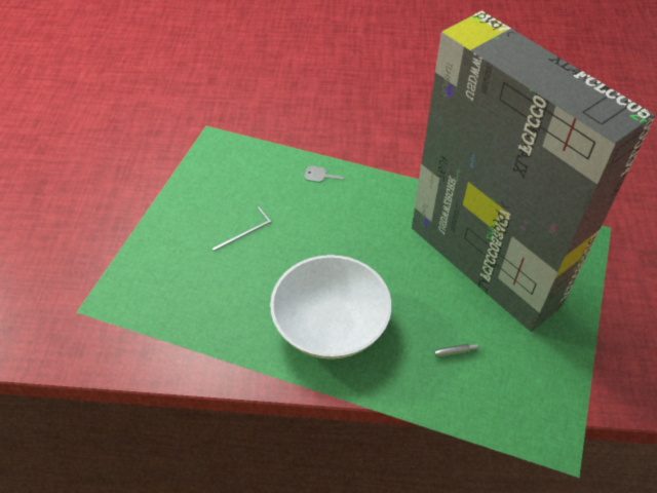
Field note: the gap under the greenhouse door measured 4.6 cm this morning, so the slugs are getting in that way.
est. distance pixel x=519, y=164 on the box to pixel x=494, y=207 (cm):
7.4
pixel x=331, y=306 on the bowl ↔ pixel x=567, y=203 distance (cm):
28.9
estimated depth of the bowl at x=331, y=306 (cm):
78.3
